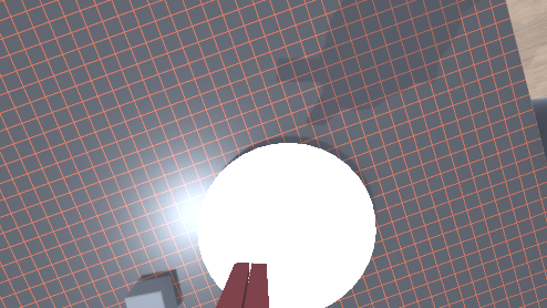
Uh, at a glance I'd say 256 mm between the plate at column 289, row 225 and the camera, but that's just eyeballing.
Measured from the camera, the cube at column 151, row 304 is 323 mm away.
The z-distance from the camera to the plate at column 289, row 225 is 353 mm.
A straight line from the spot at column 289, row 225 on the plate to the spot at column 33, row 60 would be 296 mm long.
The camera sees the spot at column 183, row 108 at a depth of 343 mm.
